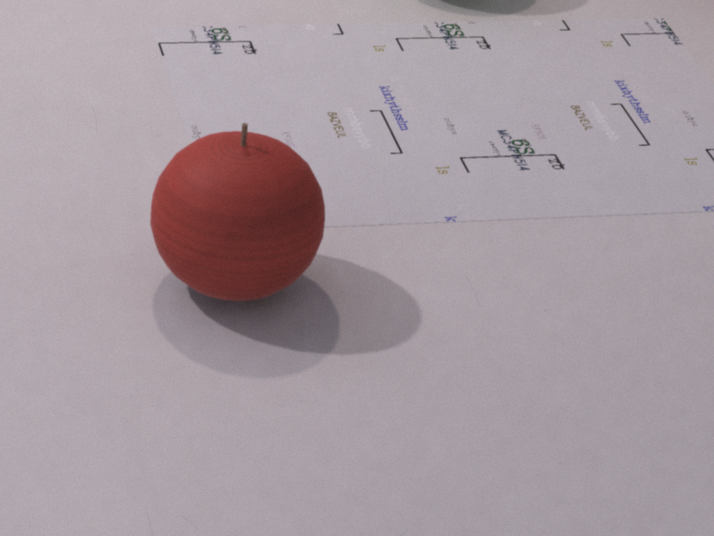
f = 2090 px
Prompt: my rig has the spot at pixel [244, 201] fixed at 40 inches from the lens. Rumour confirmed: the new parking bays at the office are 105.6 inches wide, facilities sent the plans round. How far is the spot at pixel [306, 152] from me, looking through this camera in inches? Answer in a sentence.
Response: The range from the camera to the spot at pixel [306, 152] is 47.4 inches.

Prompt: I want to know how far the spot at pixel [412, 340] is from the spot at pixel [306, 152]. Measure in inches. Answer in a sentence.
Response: The segment joining the spot at pixel [412, 340] and the spot at pixel [306, 152] has a length of 7.5 inches.

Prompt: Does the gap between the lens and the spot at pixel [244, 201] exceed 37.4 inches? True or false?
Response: true

